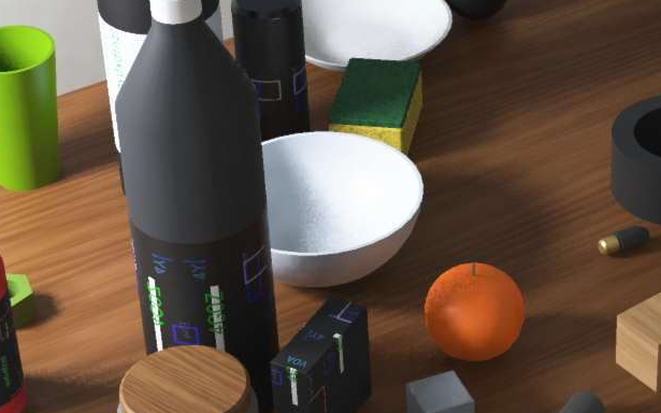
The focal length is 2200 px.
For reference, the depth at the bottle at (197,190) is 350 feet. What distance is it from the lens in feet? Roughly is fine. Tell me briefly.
350 feet can't be right. It looks like about 4 feet.
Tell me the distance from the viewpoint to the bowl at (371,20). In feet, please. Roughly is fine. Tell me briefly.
Roughly 6 feet.
